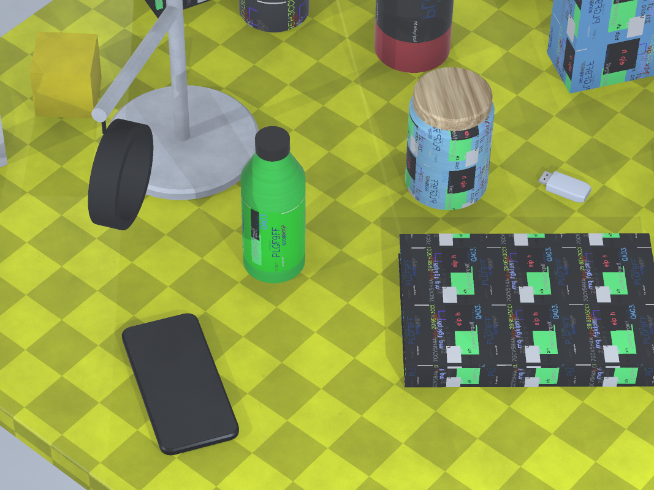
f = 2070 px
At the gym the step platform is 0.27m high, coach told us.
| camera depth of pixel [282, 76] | 2m |
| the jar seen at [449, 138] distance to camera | 1.8m |
